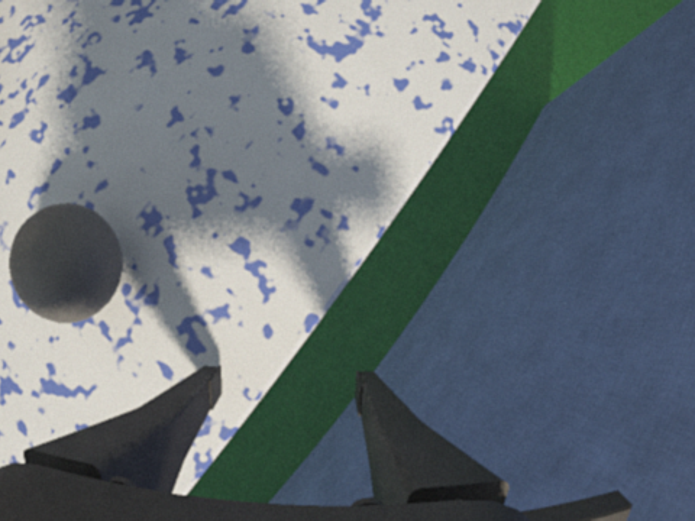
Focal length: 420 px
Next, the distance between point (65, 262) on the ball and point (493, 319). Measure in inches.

Measured in 3D, the distance from point (65, 262) on the ball to point (493, 319) is 26.2 inches.

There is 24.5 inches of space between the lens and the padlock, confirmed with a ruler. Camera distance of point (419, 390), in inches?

Measured from the camera, point (419, 390) is 29.6 inches away.

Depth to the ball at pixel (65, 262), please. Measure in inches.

The camera is separated from the ball at pixel (65, 262) by 4 inches.

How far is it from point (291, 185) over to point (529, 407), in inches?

In the real scene, point (291, 185) and point (529, 407) are separated by 16.3 inches, point to point.

